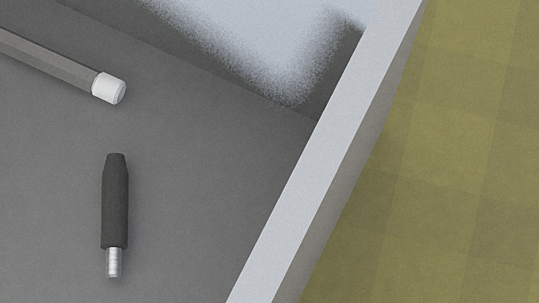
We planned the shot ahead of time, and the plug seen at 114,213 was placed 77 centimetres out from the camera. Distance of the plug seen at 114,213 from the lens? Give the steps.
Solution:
Depth = 77.0 cm, as given
No estimate is needed, so the answer is 77.0 cm.
